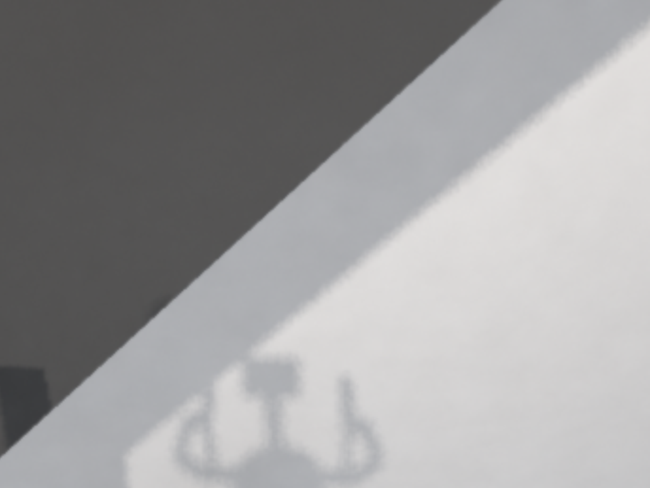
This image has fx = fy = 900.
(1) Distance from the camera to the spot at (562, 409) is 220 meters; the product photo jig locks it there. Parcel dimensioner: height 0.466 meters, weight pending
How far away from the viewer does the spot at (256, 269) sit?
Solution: 1.299 meters
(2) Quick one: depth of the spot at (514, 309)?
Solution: 1.454 meters
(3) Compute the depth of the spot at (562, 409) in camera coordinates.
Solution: 220 meters can't be right. It looks like about 1.674 meters.
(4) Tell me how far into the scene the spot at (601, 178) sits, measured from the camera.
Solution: 1.28 meters
